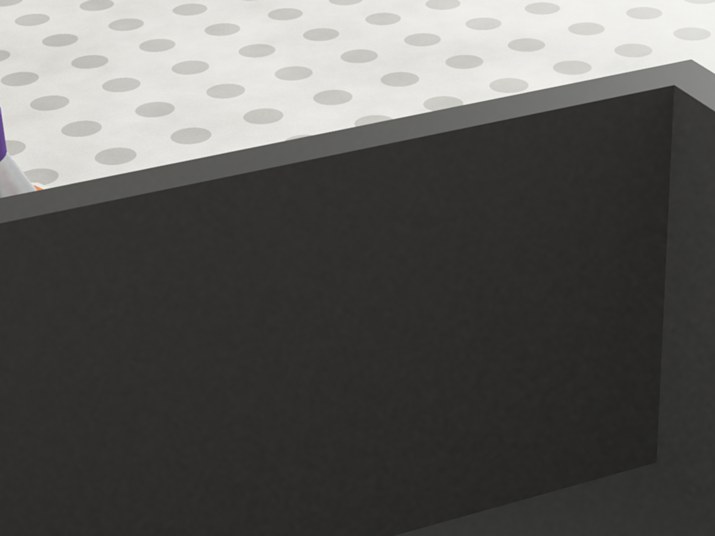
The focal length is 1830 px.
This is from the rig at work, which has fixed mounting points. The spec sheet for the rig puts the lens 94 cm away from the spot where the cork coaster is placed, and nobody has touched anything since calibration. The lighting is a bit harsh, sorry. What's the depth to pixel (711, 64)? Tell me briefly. Roughly 79.8 cm from the viewpoint.
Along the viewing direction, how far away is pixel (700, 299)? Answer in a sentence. The depth is 48.2 cm.
